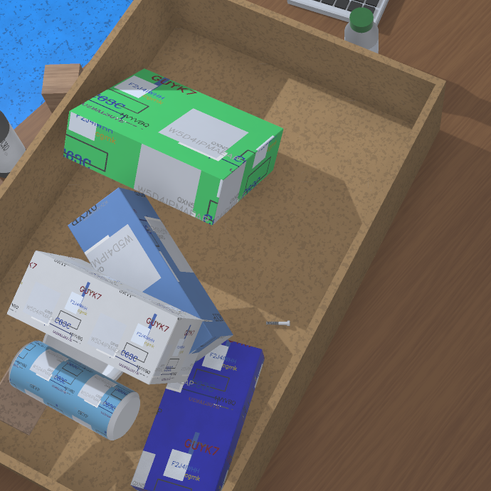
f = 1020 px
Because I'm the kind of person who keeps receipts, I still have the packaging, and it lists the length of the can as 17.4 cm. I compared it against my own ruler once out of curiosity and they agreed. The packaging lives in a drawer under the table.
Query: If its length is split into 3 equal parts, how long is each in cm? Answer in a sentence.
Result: That comes to 5.8 cm.
